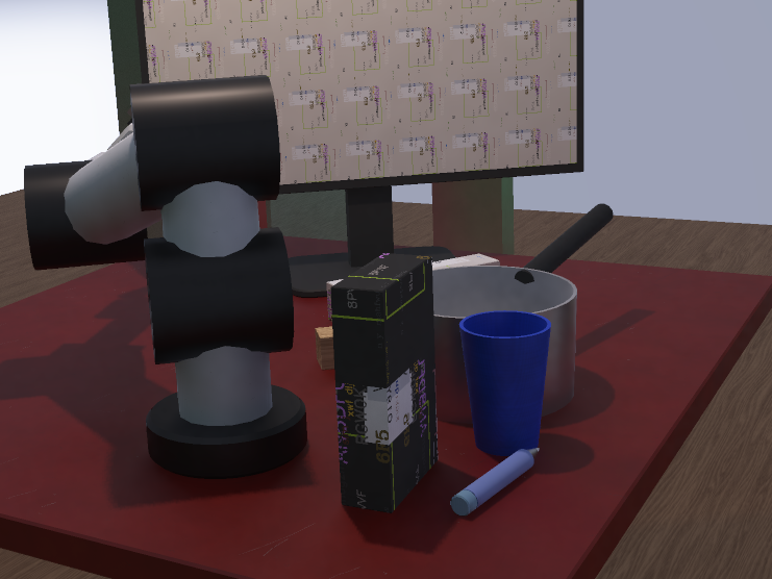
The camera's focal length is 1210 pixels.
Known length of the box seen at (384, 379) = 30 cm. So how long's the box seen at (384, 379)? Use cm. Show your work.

Actual size ≈ 30.0 cm (from the question)
Answer: 30.0 cm
